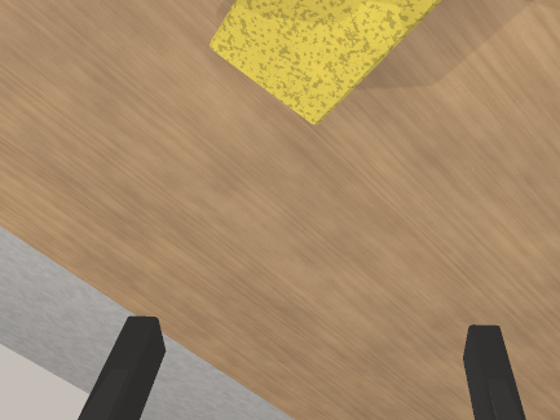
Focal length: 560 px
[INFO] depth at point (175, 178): 47 cm
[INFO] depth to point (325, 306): 53.7 cm
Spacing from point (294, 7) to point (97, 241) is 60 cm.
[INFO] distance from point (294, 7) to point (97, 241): 60 cm
